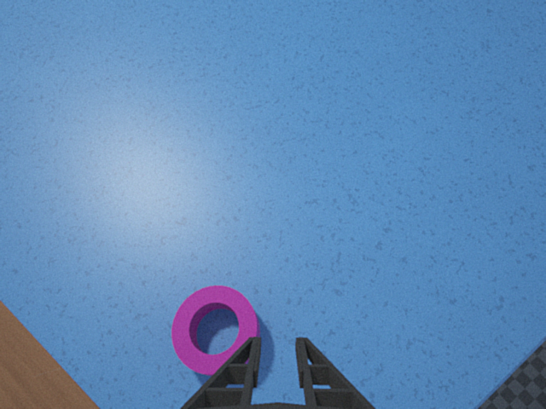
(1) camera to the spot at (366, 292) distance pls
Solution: 26.9 centimetres
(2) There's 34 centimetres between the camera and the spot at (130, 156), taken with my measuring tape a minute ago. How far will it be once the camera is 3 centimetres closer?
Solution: 31 centimetres
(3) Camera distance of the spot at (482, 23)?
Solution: 38.1 centimetres
